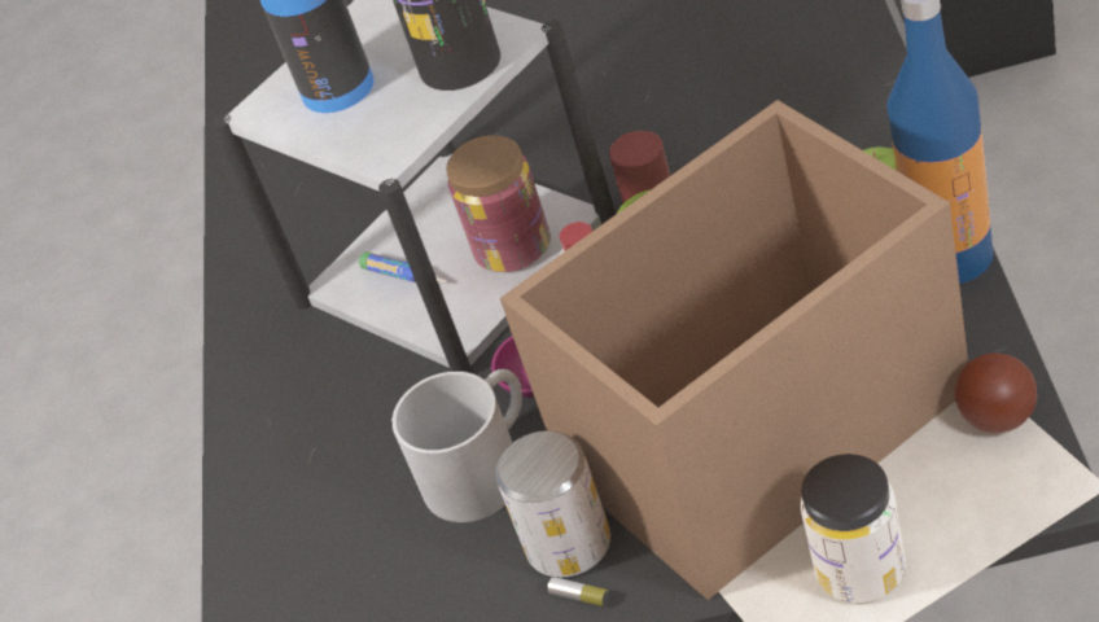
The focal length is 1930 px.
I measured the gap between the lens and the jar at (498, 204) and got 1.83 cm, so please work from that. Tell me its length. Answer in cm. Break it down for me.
1.83 cm can't be right, so I'll go by the picture.
Distance from the camera ≈ 183.4 cm
Edges: (476, 139), (519, 268)
Size in pixels = √((519 - 476)² + (268 - 139)²) = 136 px
Physical size = distance from the camera · size in pixels / focal length = 183.4 · 136 / 1930 = 12.9 cm
